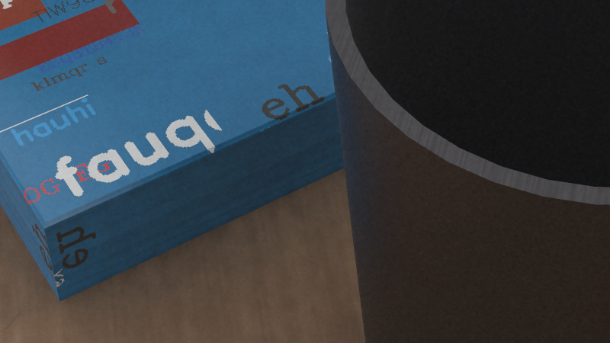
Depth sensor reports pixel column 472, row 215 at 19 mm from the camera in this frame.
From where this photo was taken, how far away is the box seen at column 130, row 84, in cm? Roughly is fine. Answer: Roughly 29 centimetres
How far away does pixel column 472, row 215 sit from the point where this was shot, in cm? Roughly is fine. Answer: That 19 mm doesn't fit this picture. I'd estimate 19 centimetres.
